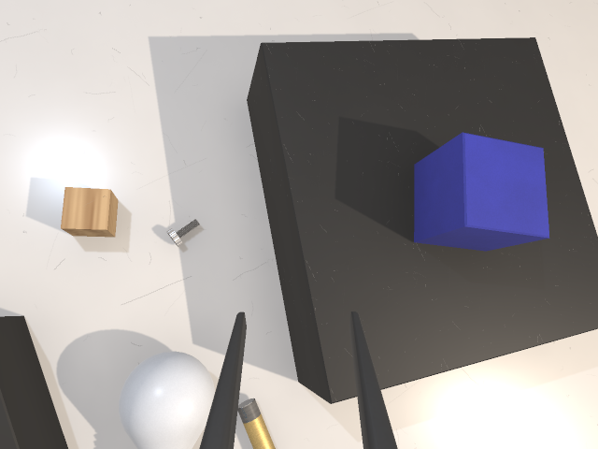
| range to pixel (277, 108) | 26.9cm |
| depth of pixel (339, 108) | 28cm |
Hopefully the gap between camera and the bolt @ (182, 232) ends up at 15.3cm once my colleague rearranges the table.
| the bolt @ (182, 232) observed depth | 30.8cm |
